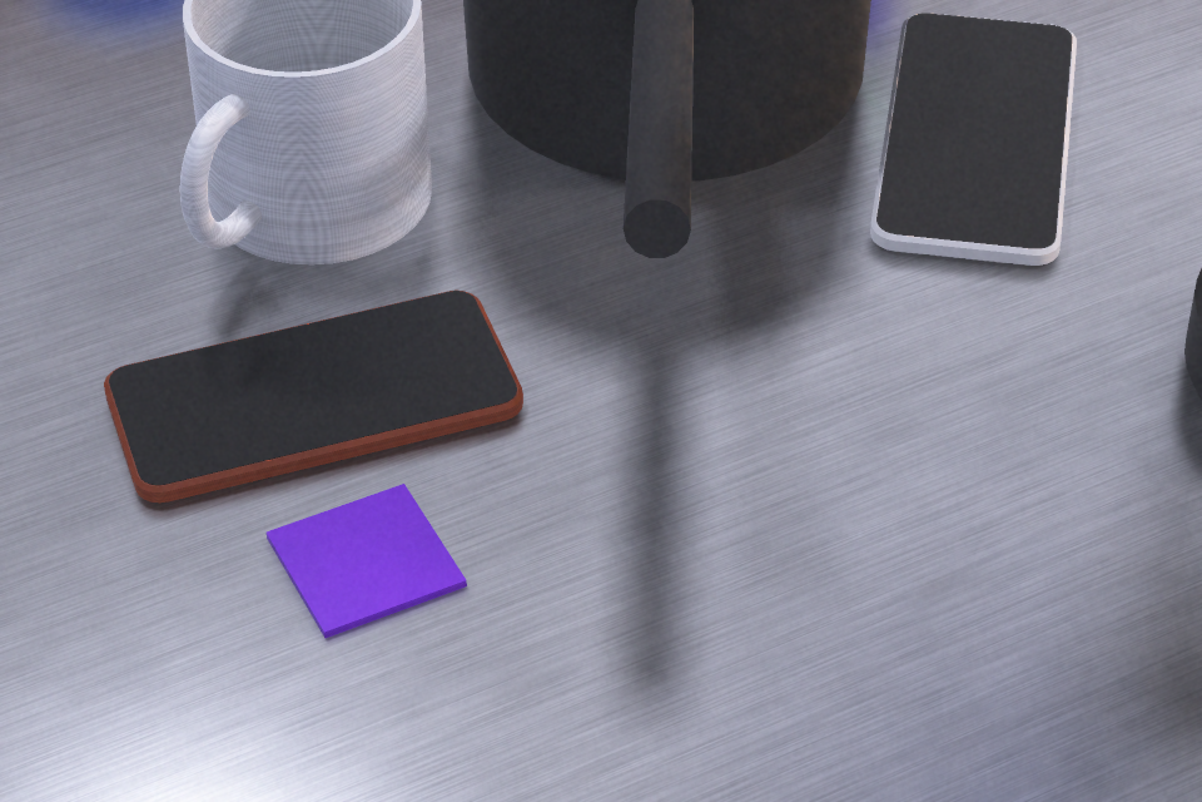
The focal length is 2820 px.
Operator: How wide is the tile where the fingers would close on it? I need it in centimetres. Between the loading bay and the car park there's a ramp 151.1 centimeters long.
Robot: about 5.2 cm
